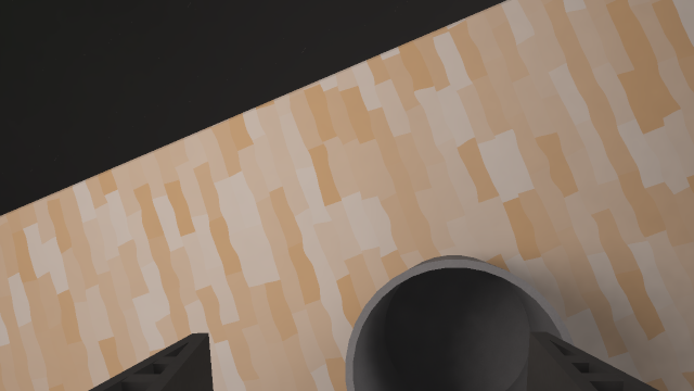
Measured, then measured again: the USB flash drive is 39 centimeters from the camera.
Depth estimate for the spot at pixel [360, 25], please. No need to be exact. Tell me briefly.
The spot at pixel [360, 25] is at a depth of 115 centimeters.
